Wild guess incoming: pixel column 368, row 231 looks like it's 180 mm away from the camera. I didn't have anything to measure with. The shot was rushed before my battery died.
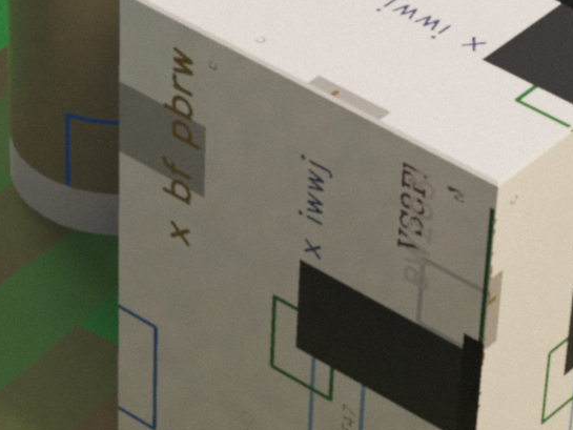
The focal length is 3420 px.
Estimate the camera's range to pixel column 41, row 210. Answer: ~992 mm
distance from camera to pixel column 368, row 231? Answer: ~786 mm
